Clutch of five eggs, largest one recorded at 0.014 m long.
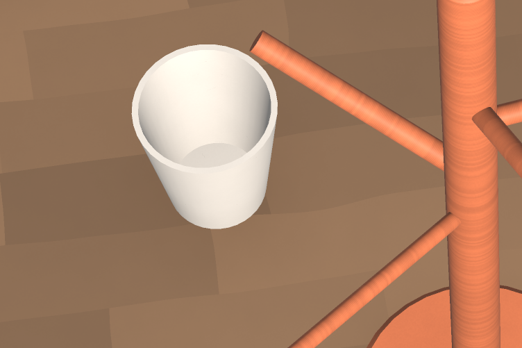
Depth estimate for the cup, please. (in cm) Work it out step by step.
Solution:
Physical span ≈ 6.5 cm
Edges: (153, 165), (276, 100)
Span in pixels = sqrt((276 - 153)^2 + (165 - 100)^2) = 139 px
Focal length ≈ 3690 px
Depth = focal length * physical span / span in pixels = 3690 * 6.5 / 139 = 172.6 cm
